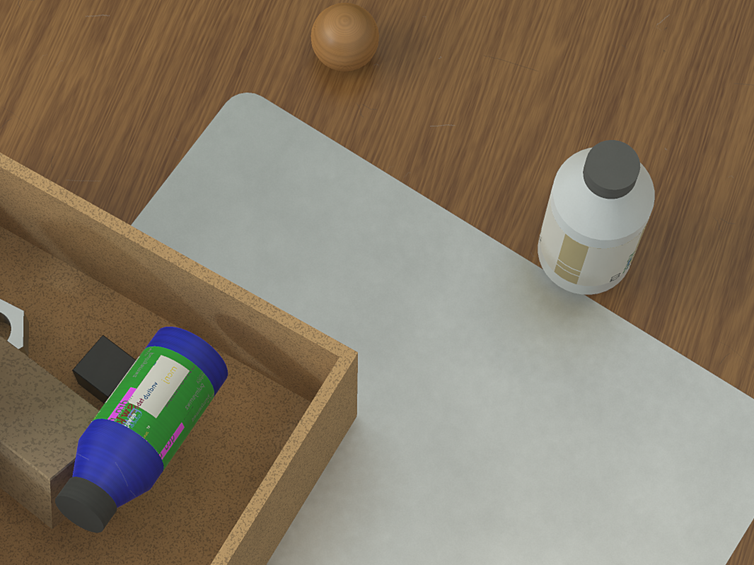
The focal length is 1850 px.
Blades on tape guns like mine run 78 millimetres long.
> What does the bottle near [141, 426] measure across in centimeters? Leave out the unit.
4.6
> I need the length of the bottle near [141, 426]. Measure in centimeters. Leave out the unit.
12
